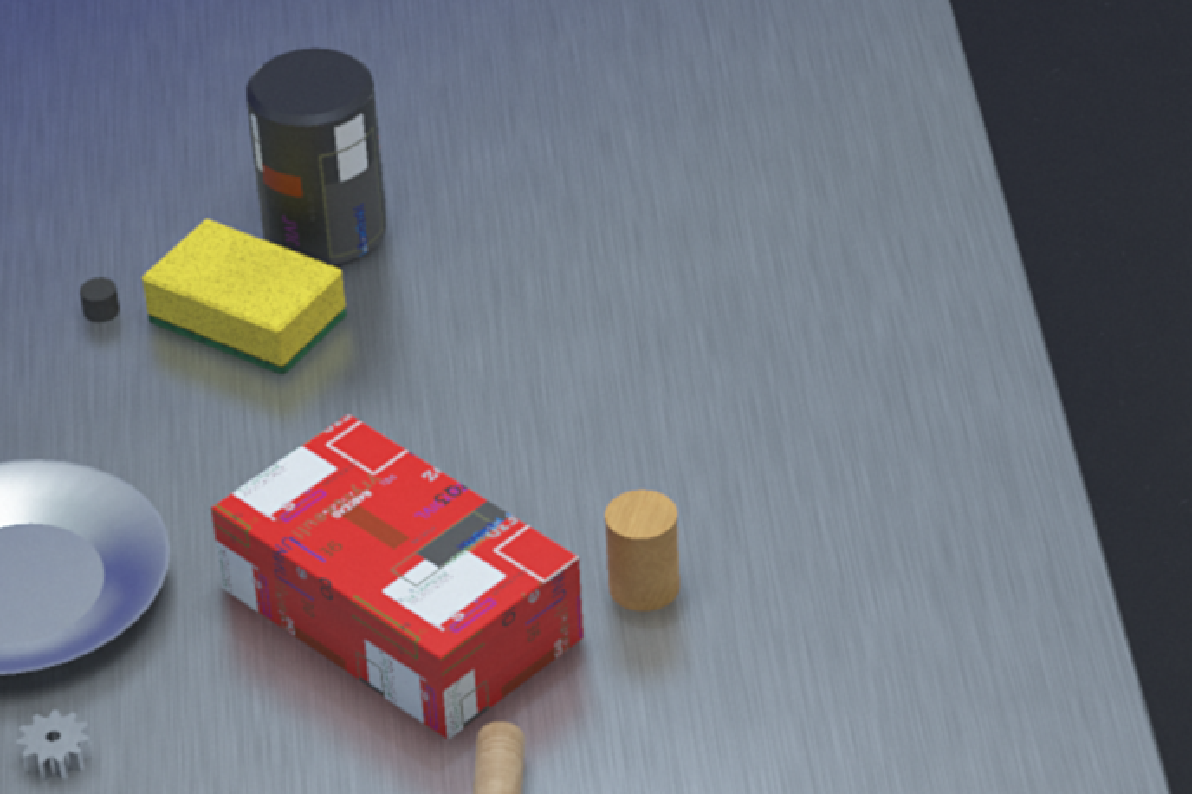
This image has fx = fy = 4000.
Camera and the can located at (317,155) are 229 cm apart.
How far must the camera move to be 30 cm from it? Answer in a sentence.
That would be 199 cm.
